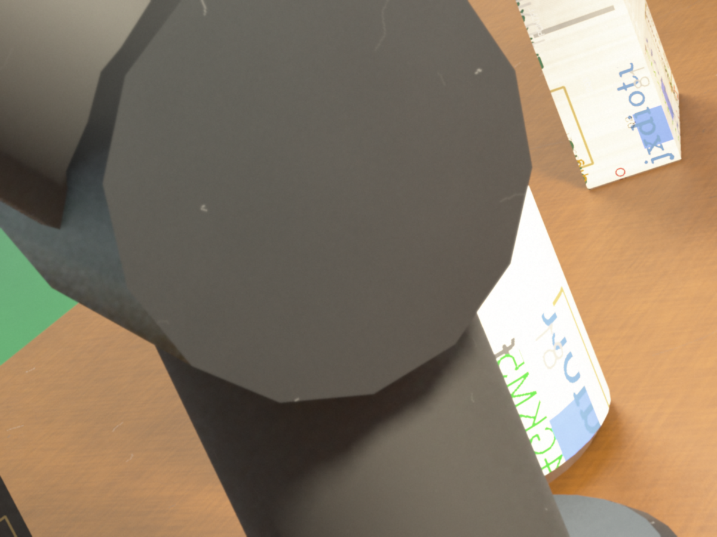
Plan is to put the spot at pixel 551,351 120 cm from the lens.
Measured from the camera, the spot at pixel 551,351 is 50.5 cm away.
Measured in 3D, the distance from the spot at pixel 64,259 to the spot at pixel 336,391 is 5.8 cm.
